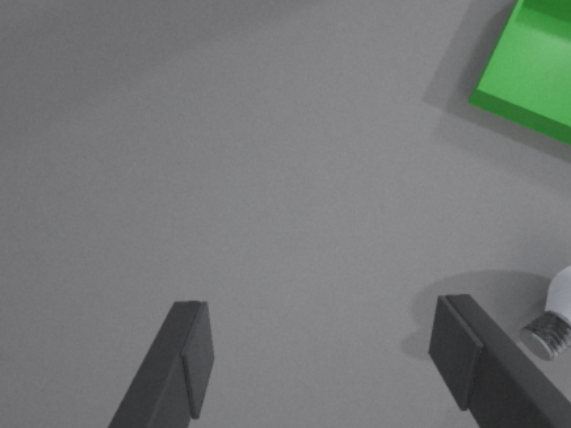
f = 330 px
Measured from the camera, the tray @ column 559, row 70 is 20.9 centimeters away.
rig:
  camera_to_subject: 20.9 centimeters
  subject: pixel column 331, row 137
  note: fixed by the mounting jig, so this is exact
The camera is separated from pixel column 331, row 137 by 20.9 centimeters.
